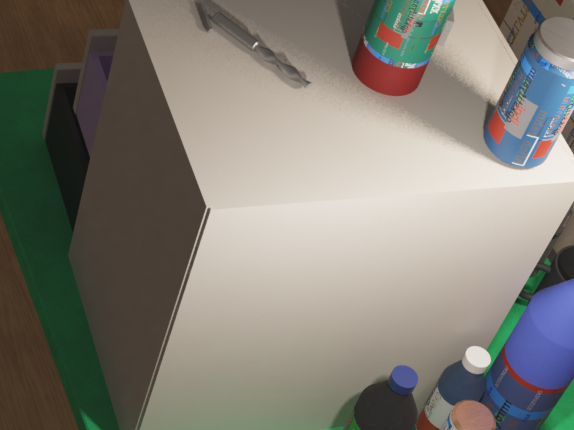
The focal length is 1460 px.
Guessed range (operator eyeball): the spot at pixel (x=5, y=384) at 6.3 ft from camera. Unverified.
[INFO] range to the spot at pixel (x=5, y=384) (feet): 8.8
